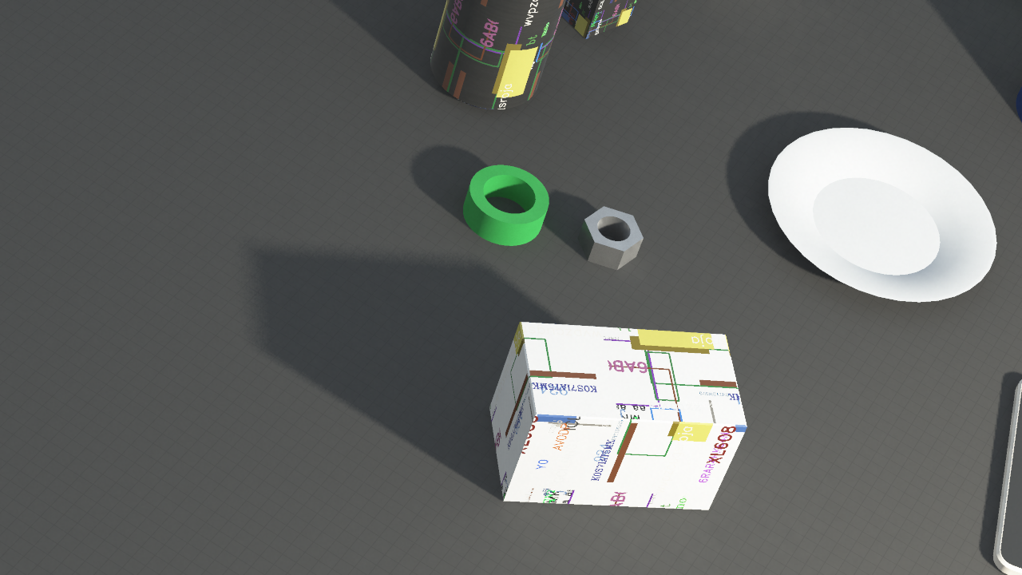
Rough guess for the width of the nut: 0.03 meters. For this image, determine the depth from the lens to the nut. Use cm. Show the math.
Actual size ≈ 3.6 cm
Edges: (581, 228), (639, 247)
Apparent size = √((639 − 581)² + (247 − 228)²) = 61 px
Focal length ≈ 2590 px
Depth = focal length × actual size ÷ apparent size = 2590 × 3.6 ÷ 61 = 152.9 cm
